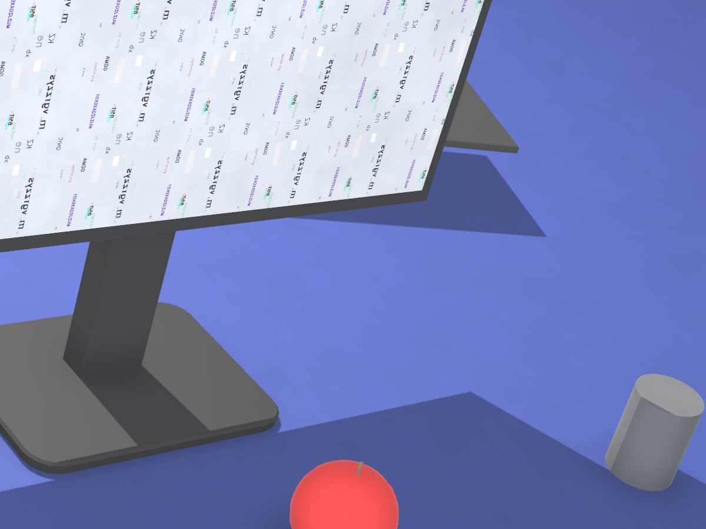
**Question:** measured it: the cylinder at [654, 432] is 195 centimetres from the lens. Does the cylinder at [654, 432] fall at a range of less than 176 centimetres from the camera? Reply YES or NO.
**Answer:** NO

